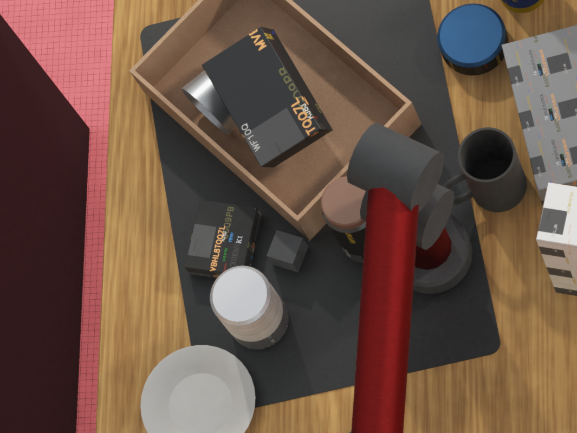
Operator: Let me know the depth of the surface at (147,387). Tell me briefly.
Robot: Somewhere near 3.23 m.
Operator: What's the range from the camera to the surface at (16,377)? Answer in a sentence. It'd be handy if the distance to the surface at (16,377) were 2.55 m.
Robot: It's 3.63 m away.
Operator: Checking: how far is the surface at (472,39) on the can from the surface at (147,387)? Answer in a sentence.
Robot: The distance is about 0.58 m.
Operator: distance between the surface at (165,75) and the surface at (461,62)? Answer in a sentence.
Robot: That's roughly 0.38 m.
